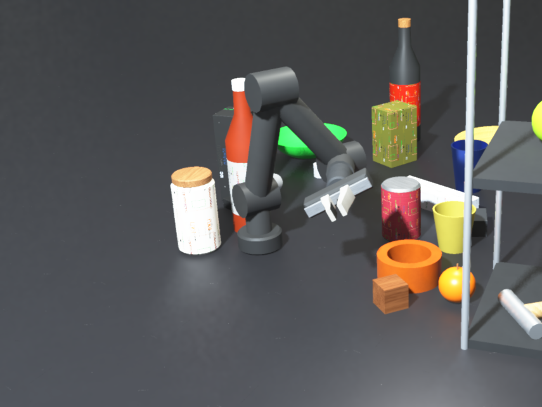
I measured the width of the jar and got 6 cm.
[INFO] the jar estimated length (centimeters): 13
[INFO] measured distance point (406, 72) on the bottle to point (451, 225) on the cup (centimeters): 50
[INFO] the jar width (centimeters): 6
